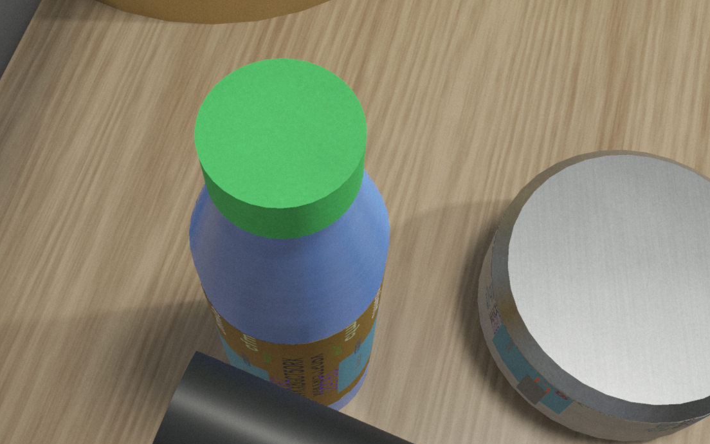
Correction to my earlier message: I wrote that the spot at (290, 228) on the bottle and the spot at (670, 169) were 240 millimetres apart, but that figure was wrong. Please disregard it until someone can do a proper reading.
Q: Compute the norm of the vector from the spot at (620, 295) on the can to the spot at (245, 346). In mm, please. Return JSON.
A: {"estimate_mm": 112}
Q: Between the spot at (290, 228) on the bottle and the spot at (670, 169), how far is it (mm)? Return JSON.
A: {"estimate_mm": 159}
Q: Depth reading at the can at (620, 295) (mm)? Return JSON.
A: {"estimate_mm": 255}
